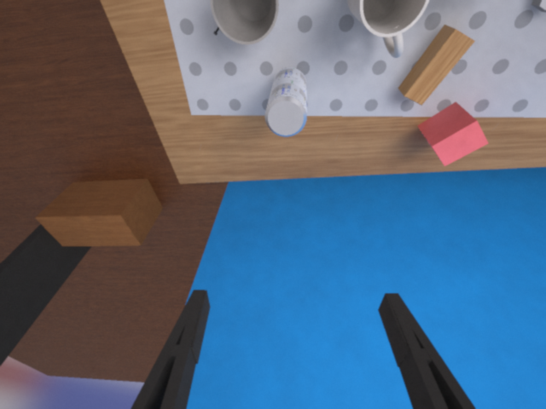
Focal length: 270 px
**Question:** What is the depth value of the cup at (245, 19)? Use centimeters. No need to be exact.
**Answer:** About 38 centimetres

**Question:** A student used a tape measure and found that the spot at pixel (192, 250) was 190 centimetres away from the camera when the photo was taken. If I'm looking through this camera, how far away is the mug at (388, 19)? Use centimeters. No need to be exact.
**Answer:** About 35 centimetres

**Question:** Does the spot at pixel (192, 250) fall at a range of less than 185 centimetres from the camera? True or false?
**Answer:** False

